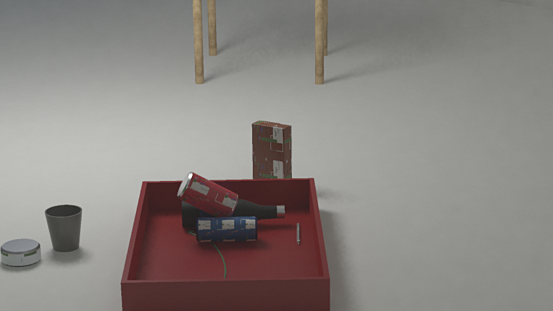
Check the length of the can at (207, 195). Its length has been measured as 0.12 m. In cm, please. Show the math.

Actual size = 12.0 cm (your figure)
Answer: 12.0 cm
